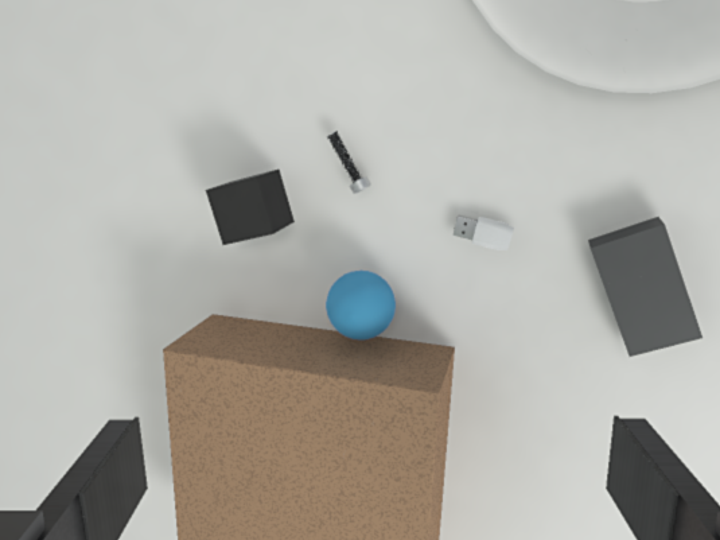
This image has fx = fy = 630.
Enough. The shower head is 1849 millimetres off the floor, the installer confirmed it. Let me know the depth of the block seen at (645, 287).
Estimated at 341 millimetres.
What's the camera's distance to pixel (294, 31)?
373 millimetres, roughly.
